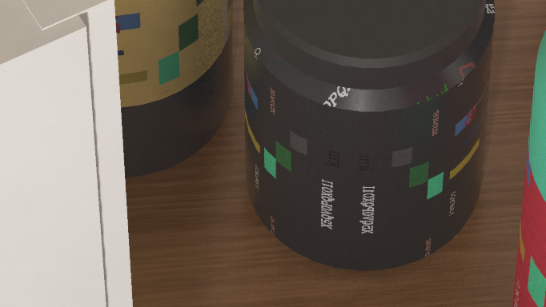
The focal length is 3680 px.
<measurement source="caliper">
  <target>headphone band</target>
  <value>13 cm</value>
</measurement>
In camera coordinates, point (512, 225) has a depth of 119.8 cm.
